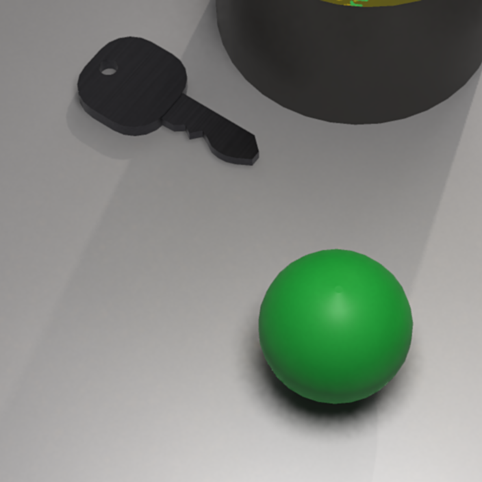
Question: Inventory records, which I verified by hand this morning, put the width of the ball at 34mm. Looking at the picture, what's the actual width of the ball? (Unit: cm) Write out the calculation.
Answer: Real size = 3.4 cm, as given
So the width is 3.4 cm.
